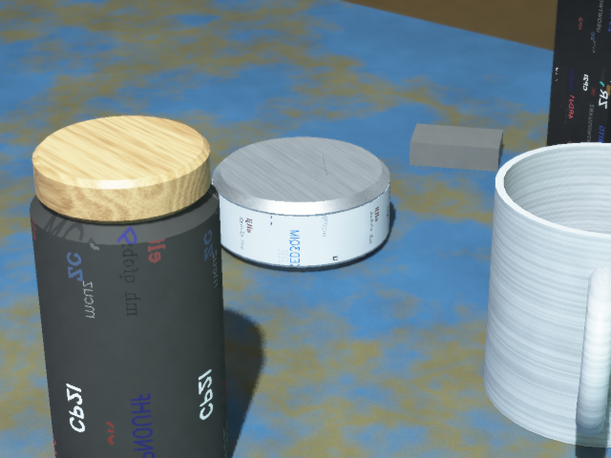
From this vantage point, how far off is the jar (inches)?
About 17.5 inches.
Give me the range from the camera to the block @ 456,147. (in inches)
About 29.2 inches.
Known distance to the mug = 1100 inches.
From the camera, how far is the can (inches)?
About 24.8 inches.
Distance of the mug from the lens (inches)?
That 1100 inches doesn't fit this picture. I'd estimate 19.7 inches.
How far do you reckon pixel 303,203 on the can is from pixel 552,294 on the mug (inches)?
About 6.4 inches.
